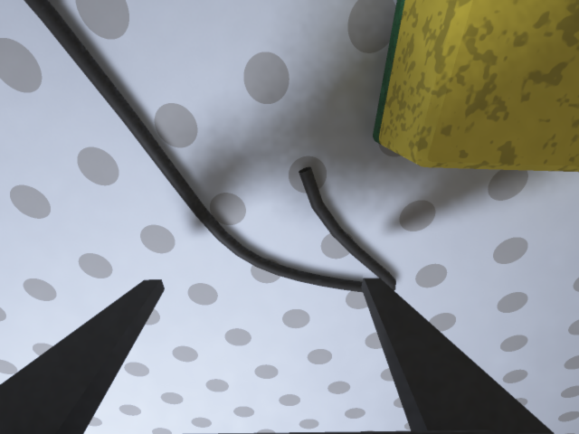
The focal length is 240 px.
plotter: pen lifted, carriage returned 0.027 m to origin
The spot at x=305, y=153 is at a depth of 0.097 m.
